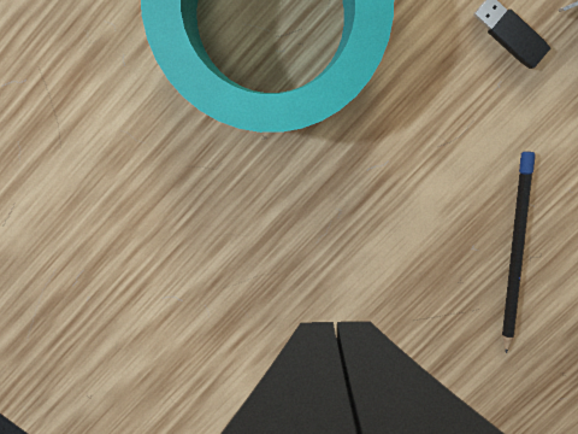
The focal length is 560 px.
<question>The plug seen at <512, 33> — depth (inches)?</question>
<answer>about 11.3 inches</answer>
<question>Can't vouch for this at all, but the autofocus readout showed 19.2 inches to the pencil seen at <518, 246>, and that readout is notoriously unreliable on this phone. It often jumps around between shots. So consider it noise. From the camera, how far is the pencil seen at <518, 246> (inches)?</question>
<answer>about 12.4 inches</answer>
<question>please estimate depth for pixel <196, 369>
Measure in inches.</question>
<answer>about 13.2 inches</answer>
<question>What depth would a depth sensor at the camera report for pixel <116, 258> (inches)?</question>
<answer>about 12.6 inches</answer>
